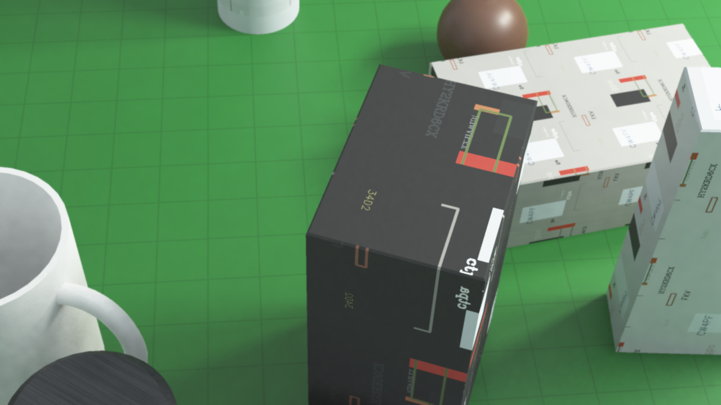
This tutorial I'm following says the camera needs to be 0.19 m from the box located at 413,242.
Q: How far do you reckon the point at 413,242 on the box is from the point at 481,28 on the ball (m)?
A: About 0.29 m
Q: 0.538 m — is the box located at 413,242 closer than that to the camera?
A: Yes
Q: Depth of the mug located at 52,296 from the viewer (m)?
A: About 0.48 m
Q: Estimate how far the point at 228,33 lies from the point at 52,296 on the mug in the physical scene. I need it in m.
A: About 0.293 m
